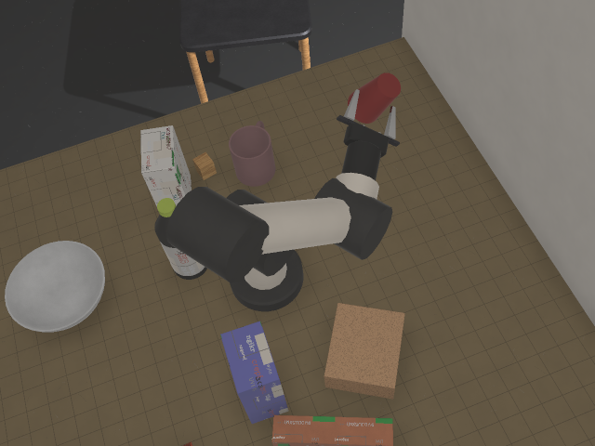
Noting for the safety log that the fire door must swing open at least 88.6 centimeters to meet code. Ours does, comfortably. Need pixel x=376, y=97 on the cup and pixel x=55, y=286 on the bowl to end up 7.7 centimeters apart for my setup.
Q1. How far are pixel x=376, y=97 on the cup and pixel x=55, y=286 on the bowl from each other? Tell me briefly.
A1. Around 70.1 centimeters.

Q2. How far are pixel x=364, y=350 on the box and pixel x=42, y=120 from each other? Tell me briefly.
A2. Roughly 206.4 centimeters in a straight line.

